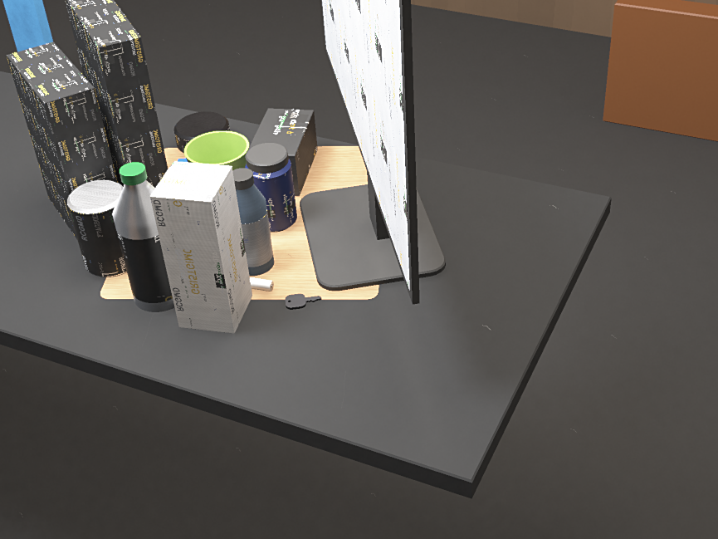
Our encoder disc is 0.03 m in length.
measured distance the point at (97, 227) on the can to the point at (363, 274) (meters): 0.34
